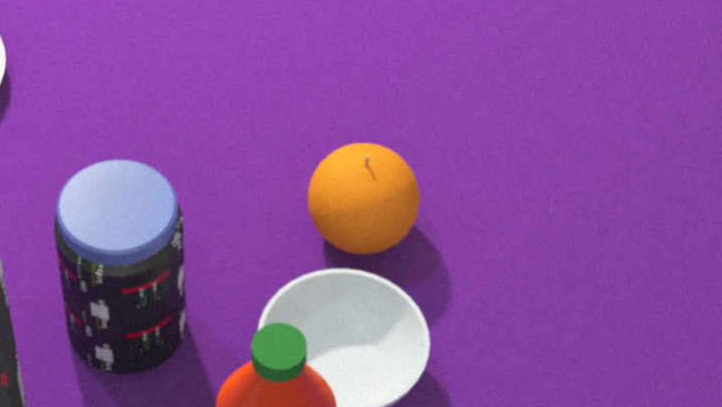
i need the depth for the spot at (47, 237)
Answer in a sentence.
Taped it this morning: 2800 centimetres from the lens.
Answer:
It looks closer to 121.7 centimetres, so I'd double-check that 2800 centimetres.
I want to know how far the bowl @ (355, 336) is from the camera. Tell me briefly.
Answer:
117.6 centimetres.
